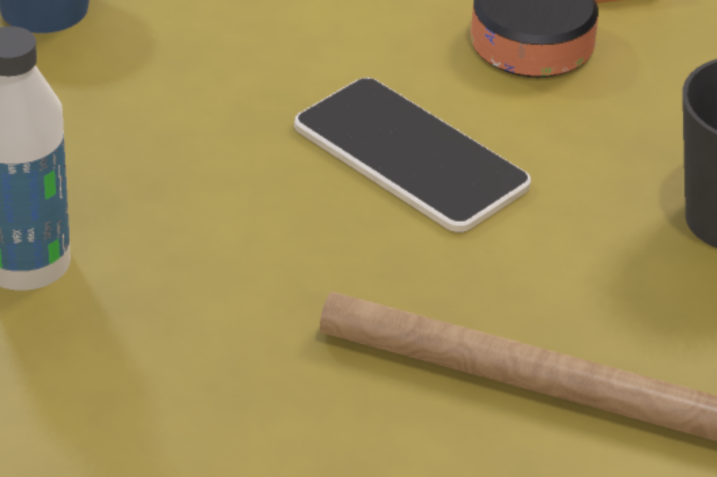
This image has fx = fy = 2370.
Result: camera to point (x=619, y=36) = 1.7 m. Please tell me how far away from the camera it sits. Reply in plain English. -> The depth is 1.7 m.
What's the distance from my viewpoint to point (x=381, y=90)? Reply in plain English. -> The depth is 1.6 m.
